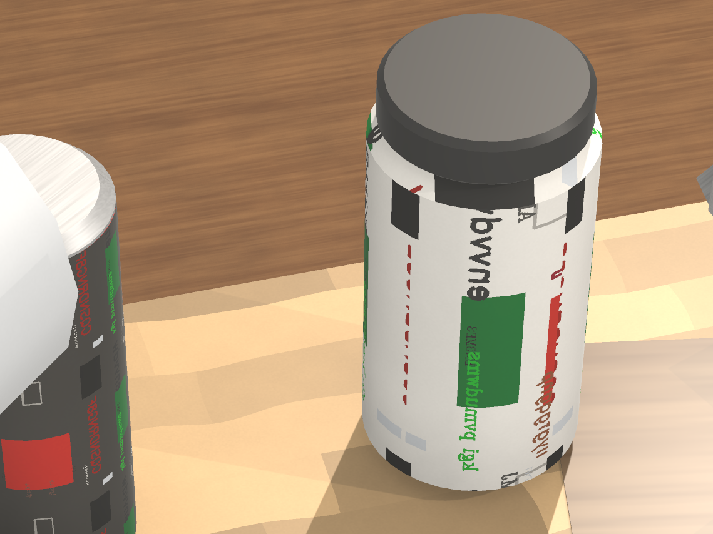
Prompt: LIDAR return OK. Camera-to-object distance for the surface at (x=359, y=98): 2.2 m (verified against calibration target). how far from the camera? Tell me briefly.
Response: According to the information above, 2.2 m.

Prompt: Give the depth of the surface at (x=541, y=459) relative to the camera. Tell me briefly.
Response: 0.83 m.

